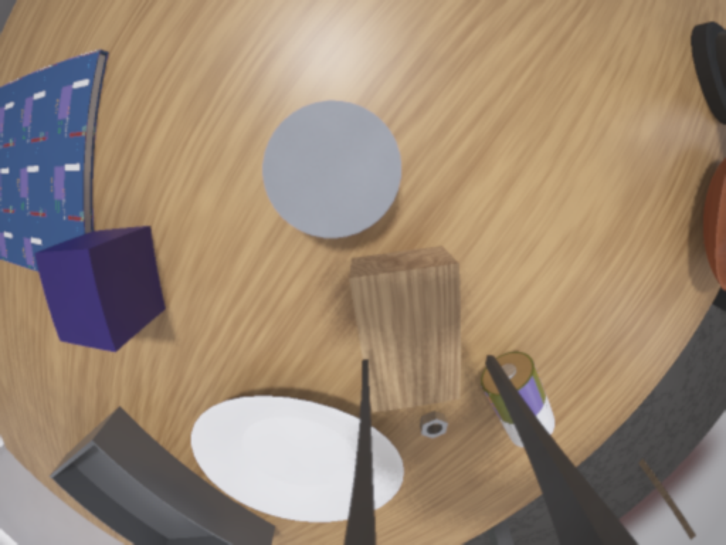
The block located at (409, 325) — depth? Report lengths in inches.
5.3
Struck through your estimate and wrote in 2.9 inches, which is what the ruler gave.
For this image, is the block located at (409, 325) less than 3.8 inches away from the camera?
yes
